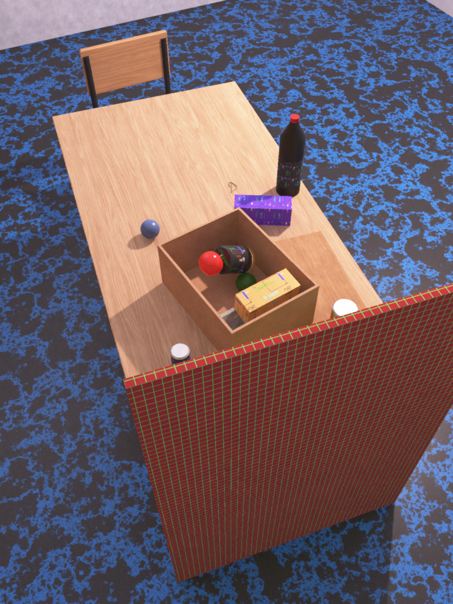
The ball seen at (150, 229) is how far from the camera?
77.9 inches

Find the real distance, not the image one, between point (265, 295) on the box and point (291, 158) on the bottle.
24.4 inches

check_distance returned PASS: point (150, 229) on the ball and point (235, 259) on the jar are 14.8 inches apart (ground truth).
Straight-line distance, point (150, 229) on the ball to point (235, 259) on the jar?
14.8 inches

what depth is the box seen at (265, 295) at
65 inches

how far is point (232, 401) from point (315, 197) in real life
90.8 inches

